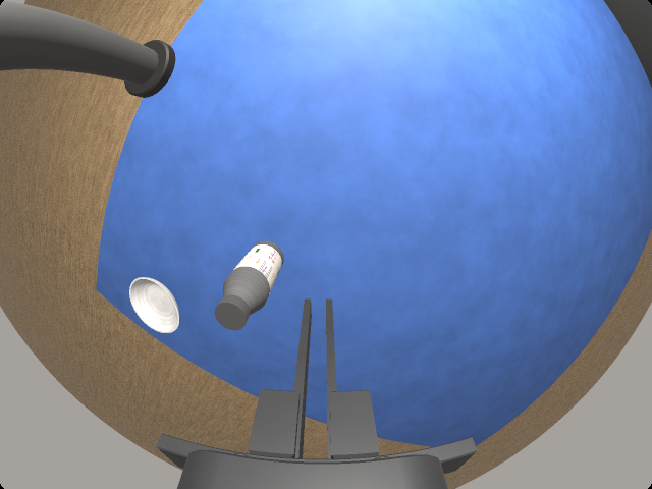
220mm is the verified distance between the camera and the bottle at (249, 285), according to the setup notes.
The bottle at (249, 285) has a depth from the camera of 220mm.
